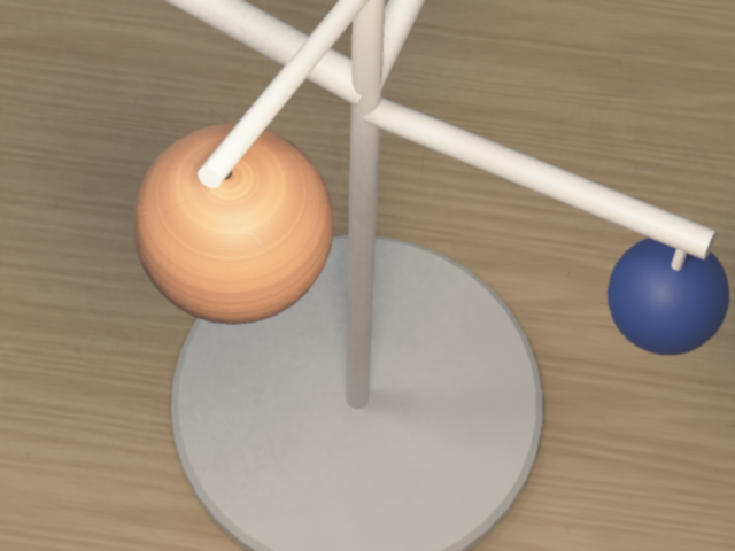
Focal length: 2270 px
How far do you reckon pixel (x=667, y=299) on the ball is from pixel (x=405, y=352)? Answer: 259mm
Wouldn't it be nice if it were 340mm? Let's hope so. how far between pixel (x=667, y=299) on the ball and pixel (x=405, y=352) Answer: 259mm
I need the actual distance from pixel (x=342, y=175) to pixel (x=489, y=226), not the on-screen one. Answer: 70mm
